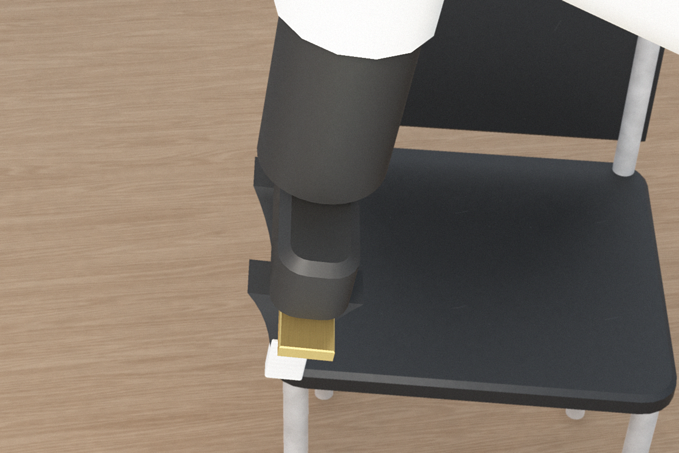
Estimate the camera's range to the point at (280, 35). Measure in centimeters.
43.8 centimeters

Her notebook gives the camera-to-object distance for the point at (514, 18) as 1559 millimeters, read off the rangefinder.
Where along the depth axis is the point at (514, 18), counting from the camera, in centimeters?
155.9 centimeters

